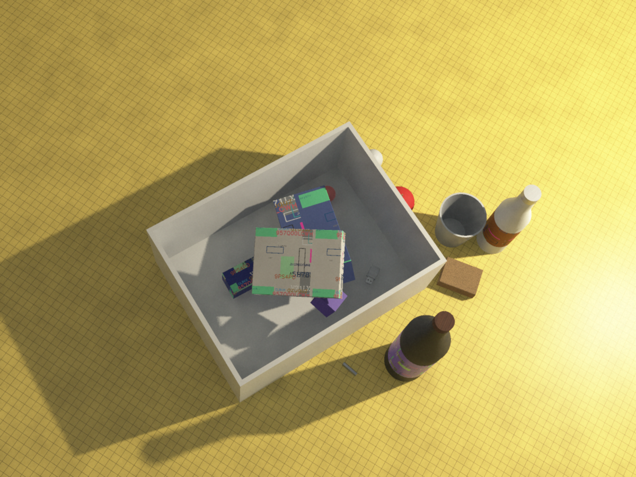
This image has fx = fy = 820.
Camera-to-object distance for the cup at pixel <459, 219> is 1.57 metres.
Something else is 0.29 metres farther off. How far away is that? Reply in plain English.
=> That comes to 1.86 metres.
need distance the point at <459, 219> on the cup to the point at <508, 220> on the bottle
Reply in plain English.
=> Straight line: 0.16 metres.
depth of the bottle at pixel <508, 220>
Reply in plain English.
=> 1.43 metres.
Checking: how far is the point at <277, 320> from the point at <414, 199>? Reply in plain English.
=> Straight line: 0.34 metres.
